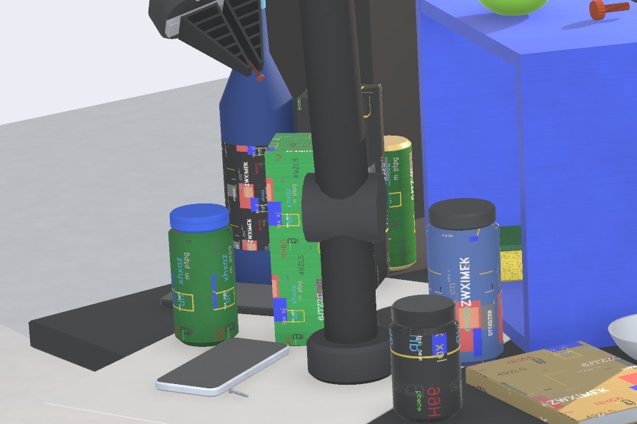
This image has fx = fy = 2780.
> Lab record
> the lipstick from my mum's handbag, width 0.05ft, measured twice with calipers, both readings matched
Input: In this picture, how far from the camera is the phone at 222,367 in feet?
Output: 8.4ft.
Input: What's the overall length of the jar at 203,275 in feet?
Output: 0.4ft.
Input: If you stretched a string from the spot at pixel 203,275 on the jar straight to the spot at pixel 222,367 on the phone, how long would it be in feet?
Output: 0.4ft.
